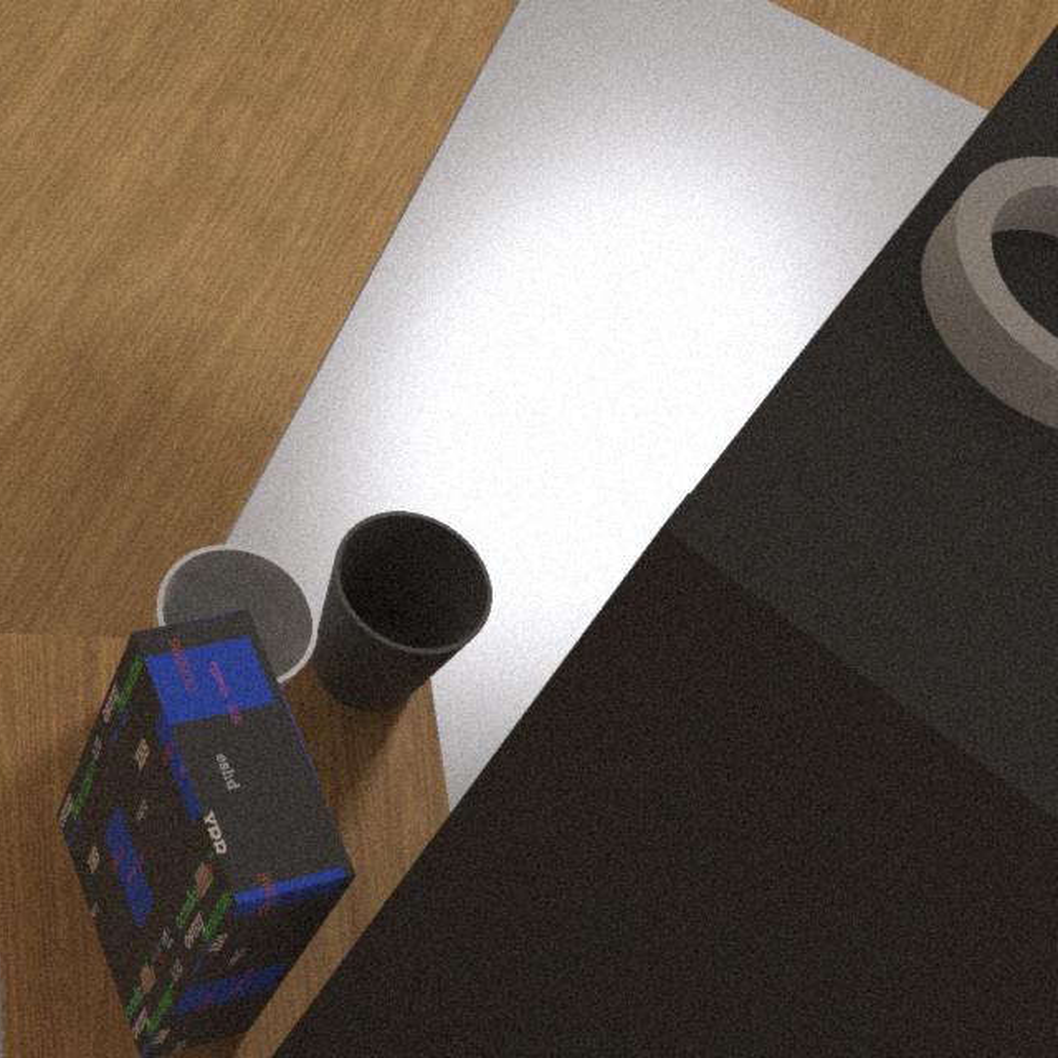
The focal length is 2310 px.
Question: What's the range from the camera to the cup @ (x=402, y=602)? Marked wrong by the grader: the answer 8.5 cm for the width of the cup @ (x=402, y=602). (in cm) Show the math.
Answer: Physical size ≈ 11.4 cm
Edges: (315, 671), (462, 537)
Size in pixels = √((462 − 315)² + (671 − 537)²) = 199 px
Depth = focal length × physical size ÷ size in pixels = 2310 × 11.4 ÷ 199 = 132.3 cm
